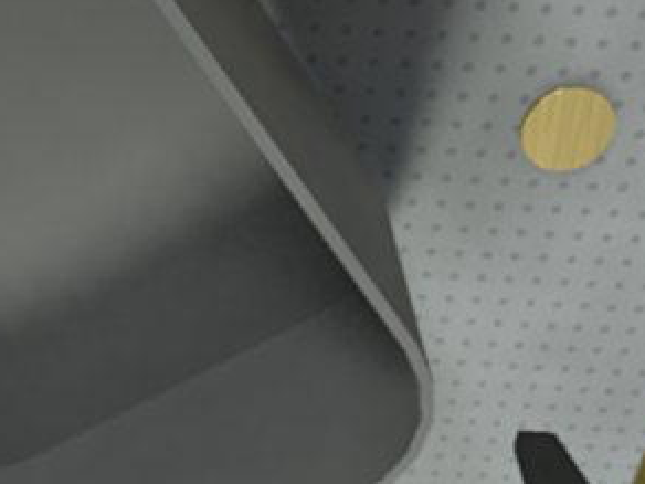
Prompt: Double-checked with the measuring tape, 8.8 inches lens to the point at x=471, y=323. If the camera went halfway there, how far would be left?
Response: That comes to 4.4 inches.

